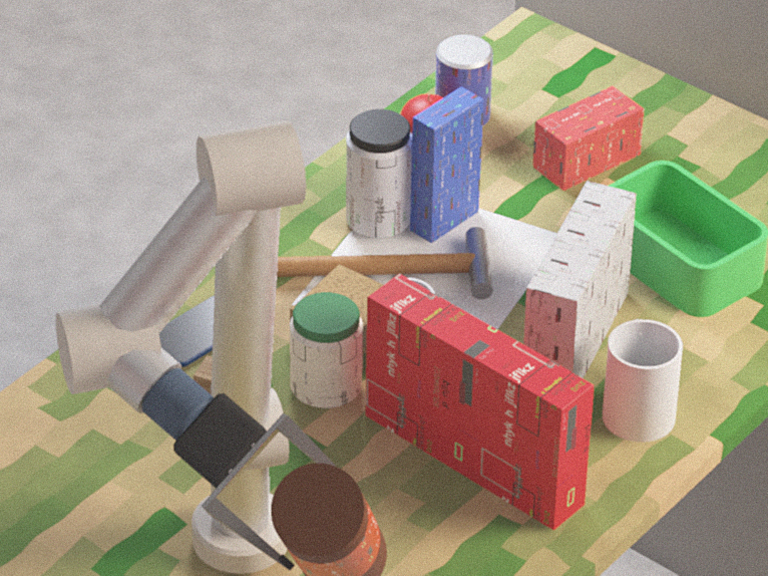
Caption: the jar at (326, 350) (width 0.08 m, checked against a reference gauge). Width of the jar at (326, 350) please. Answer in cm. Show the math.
Actual size ≈ 8.0 cm (your figure)
Answer: 8.0 cm
